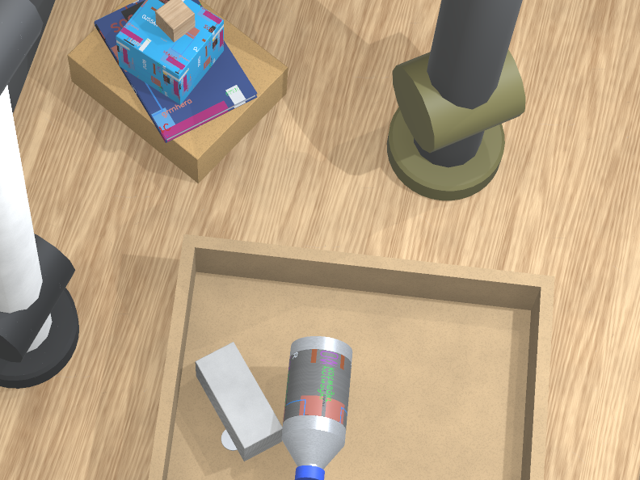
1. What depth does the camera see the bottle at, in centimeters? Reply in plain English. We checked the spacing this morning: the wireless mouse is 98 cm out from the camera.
Its depth is about 190 cm.
